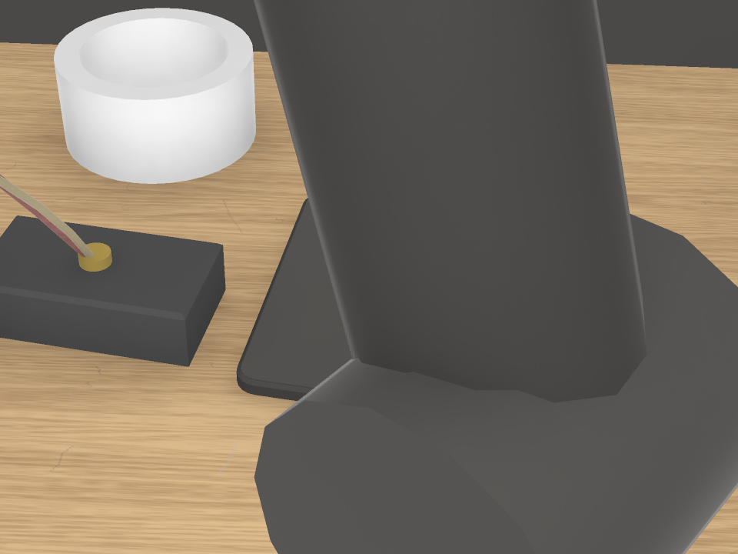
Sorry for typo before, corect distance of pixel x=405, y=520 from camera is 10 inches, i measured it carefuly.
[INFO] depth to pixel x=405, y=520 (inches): 10
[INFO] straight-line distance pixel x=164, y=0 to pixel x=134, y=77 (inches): 61
